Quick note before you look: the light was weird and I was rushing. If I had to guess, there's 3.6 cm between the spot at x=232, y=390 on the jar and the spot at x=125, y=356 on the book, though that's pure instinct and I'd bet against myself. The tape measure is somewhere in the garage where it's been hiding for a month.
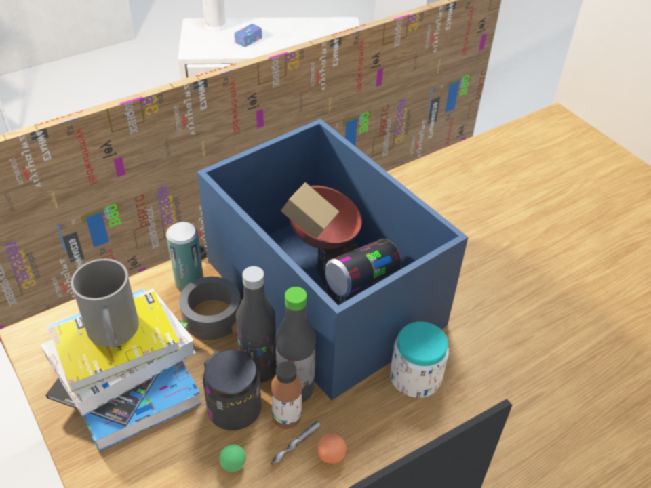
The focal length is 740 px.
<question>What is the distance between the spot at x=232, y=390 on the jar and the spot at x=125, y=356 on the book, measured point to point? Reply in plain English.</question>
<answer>Close to 17.8 cm.</answer>
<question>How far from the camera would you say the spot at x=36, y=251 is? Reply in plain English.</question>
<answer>Its depth is about 154.1 cm.</answer>
